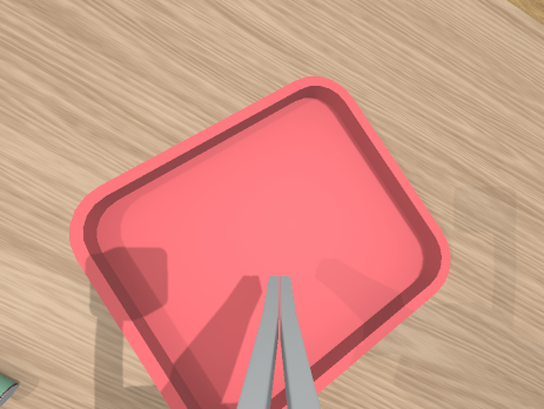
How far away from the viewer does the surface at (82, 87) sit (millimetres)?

206 millimetres

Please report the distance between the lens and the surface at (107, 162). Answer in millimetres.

200 millimetres

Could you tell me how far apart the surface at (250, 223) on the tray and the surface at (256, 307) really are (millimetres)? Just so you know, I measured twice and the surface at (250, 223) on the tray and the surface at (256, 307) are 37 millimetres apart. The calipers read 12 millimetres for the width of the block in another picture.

37 millimetres

